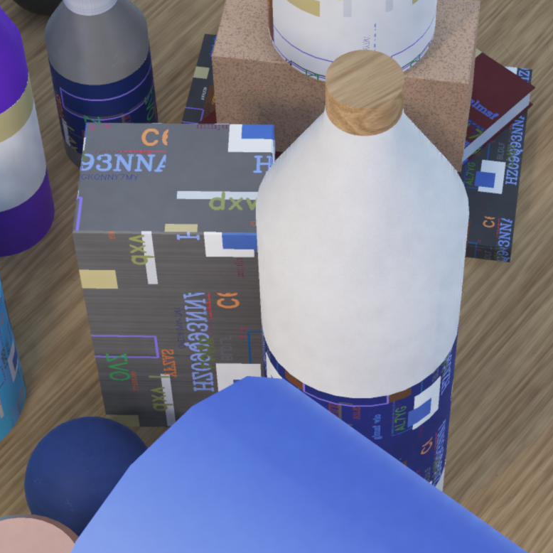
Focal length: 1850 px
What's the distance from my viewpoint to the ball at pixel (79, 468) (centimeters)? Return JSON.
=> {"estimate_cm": 88.8}
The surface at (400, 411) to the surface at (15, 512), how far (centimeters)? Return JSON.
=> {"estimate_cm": 23.7}
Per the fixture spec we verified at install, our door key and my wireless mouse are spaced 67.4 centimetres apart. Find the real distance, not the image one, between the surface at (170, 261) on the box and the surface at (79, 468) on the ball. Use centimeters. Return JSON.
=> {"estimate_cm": 11.3}
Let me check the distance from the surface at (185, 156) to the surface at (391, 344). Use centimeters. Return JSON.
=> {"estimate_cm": 15.6}
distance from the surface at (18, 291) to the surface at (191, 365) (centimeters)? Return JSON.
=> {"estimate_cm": 14.8}
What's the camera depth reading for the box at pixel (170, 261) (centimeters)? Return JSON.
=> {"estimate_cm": 85.6}
